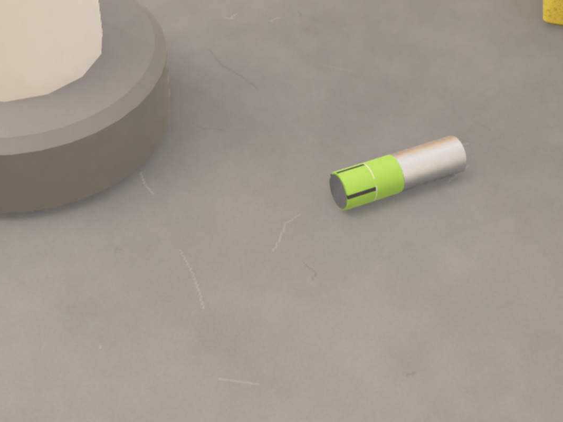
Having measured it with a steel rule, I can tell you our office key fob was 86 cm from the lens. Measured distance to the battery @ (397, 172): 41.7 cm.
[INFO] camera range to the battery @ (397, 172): 41.7 cm
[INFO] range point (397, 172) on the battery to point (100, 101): 13.1 cm
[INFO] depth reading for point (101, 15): 44.5 cm
